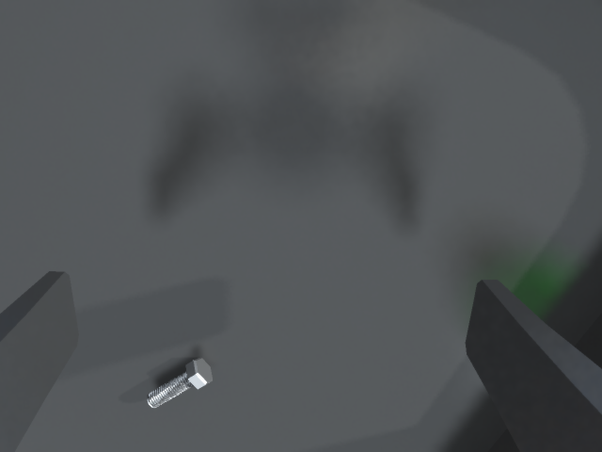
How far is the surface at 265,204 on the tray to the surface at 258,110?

Roughly 1 inch

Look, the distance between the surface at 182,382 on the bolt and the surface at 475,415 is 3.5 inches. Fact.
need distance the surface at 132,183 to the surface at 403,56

Roughly 2.8 inches

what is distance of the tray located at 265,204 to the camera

Roughly 4.9 inches

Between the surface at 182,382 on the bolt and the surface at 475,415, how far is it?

3.5 inches

